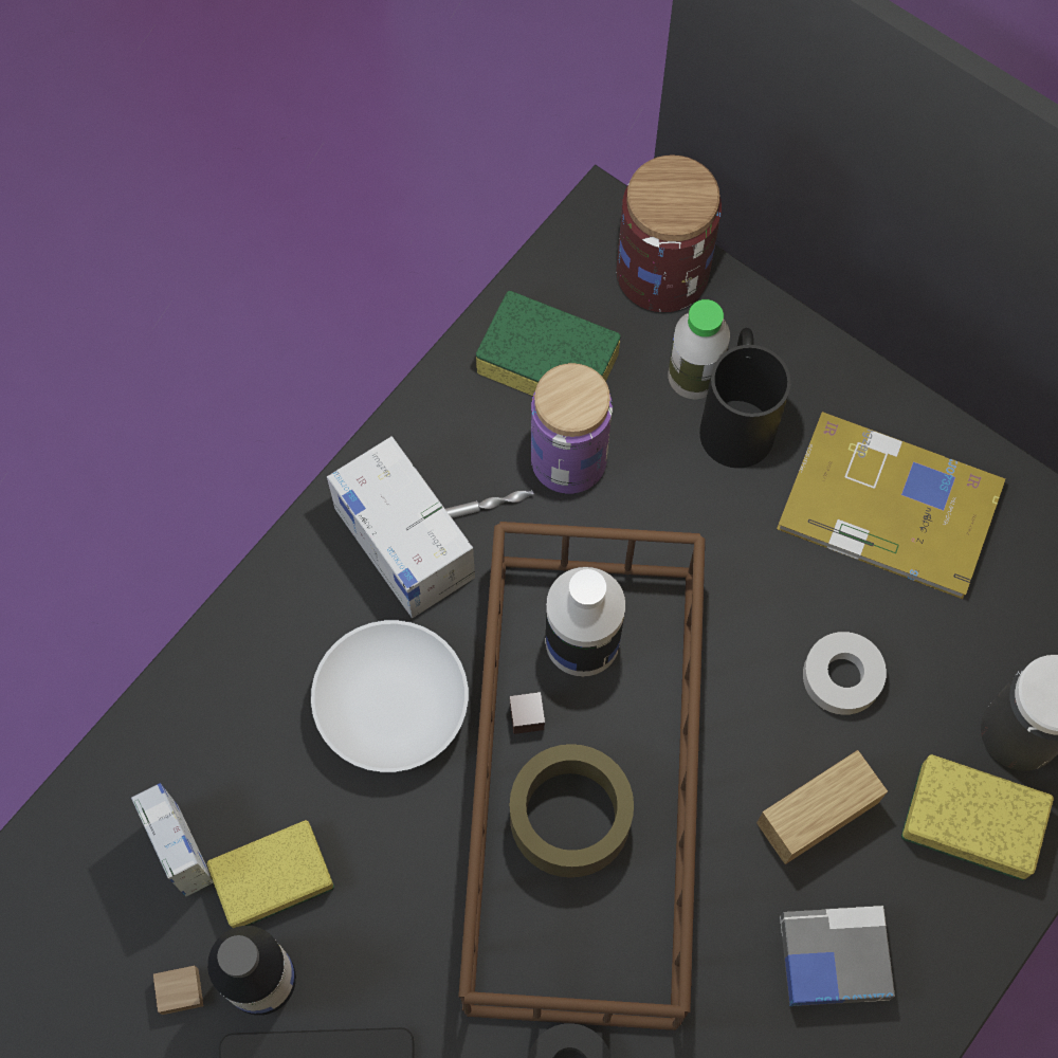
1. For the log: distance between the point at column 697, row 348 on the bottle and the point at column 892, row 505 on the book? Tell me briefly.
roughly 0.23 metres
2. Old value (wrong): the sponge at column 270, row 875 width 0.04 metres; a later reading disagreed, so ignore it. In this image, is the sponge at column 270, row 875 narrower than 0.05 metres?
nope
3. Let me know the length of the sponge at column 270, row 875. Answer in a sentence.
I'd say 0.09 metres.
